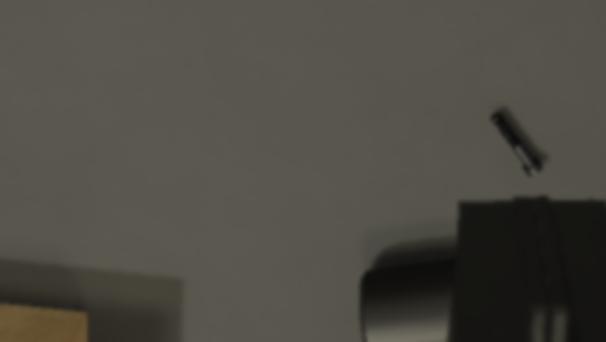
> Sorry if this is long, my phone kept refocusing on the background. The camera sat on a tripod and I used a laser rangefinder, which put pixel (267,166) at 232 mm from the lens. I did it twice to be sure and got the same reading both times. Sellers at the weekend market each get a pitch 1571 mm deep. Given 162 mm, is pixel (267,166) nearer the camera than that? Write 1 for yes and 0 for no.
0
